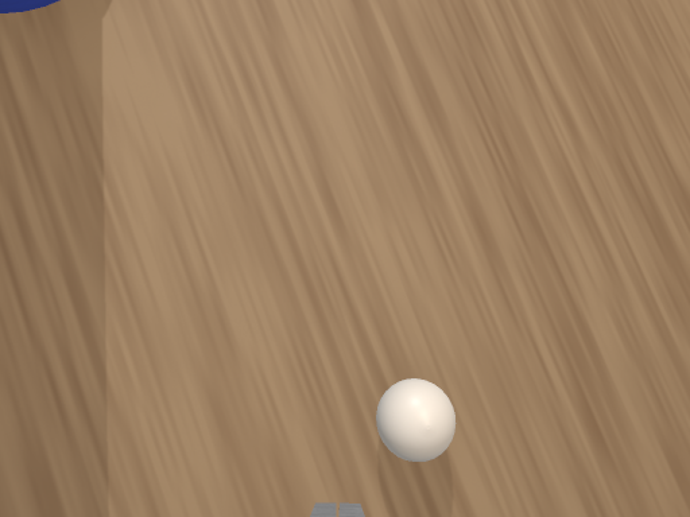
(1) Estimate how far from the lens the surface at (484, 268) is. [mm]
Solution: approximately 187 mm
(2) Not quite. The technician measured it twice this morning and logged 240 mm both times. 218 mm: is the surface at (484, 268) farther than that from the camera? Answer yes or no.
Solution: yes
